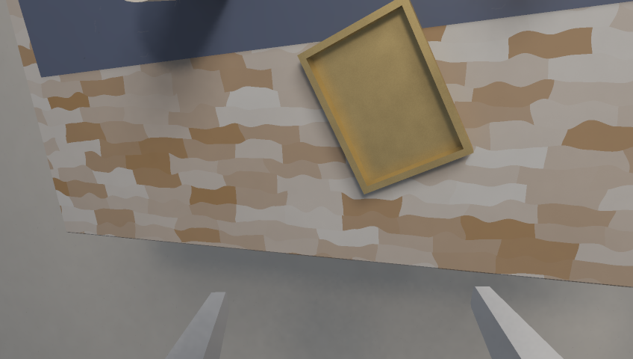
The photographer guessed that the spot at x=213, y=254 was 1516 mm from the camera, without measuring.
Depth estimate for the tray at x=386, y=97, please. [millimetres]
336

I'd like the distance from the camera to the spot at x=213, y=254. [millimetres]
1297

